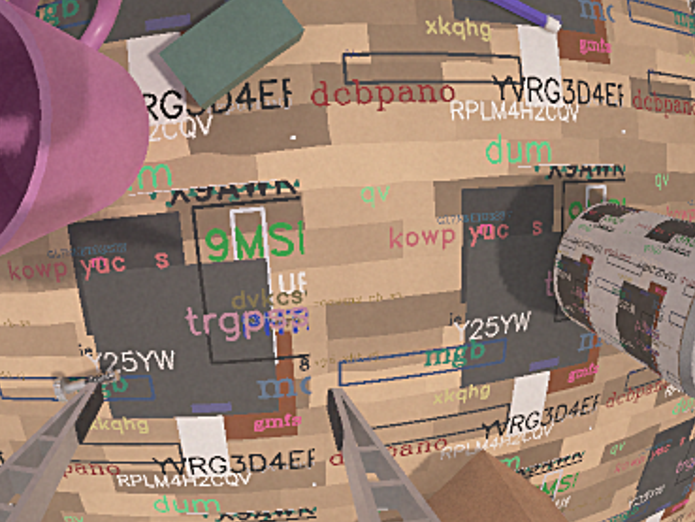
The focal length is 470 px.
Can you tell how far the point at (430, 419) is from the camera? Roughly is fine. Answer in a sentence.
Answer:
The camera sees the point at (430, 419) at a depth of 11 inches.
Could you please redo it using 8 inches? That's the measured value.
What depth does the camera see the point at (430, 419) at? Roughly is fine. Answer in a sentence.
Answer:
Along the camera's viewing axis, the point at (430, 419) is 8 inches out.
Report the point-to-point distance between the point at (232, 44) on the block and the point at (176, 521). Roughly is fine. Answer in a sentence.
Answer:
The segment joining the point at (232, 44) on the block and the point at (176, 521) has a length of 8 inches.
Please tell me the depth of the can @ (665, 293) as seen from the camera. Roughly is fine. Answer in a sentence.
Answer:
The depth at the can @ (665, 293) is 5 inches.
